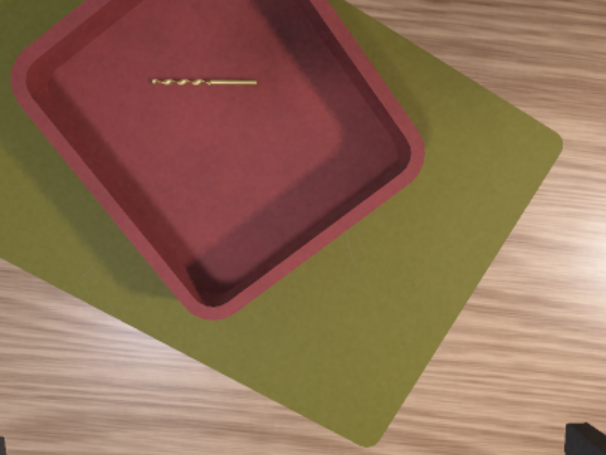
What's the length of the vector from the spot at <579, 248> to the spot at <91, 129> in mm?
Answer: A string stretched from the spot at <579, 248> to the spot at <91, 129> would measure 308 millimetres.
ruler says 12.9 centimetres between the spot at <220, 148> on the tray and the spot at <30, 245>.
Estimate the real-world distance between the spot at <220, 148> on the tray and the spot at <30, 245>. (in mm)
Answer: The 3D distance between the spot at <220, 148> on the tray and the spot at <30, 245> comes to 129 millimetres.
